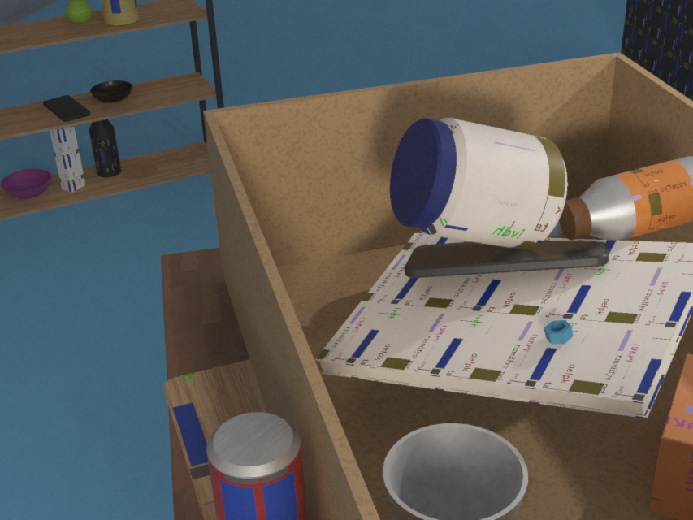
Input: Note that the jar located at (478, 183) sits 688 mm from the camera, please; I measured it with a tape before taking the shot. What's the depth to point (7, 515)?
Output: 1568 mm.
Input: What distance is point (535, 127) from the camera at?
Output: That's 957 mm.
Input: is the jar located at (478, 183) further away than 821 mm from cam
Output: No.
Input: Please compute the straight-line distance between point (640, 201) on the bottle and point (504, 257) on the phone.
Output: I get 107 mm.
